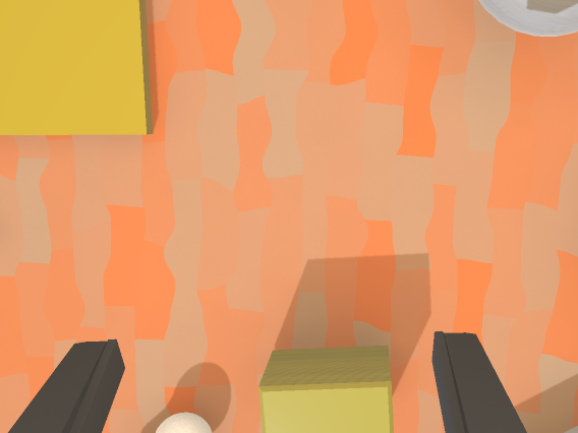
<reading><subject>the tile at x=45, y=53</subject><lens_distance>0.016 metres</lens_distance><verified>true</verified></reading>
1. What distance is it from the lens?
0.016 metres can't be right. It looks like about 0.236 metres.
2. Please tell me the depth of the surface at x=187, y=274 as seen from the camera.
0.251 metres
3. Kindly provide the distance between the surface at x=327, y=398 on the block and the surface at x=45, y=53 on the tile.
0.162 metres
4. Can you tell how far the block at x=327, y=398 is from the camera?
0.214 metres
